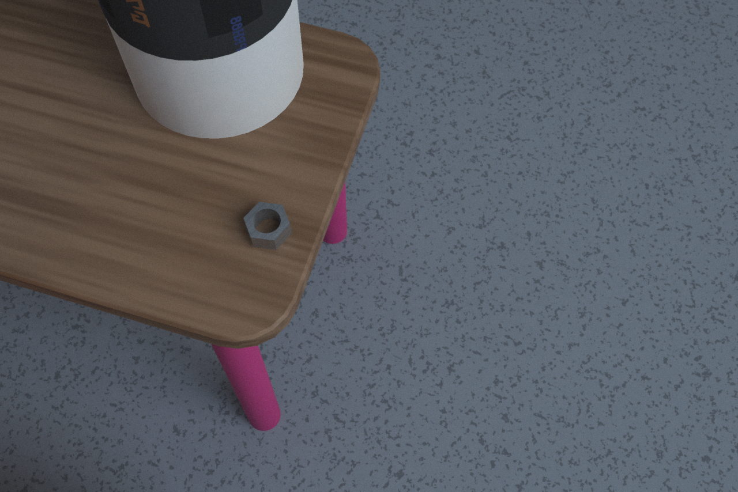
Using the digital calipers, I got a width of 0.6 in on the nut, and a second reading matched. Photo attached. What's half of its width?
That comes to 0.3 in.
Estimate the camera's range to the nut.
The distance from the camera to the nut is 11.7 in.
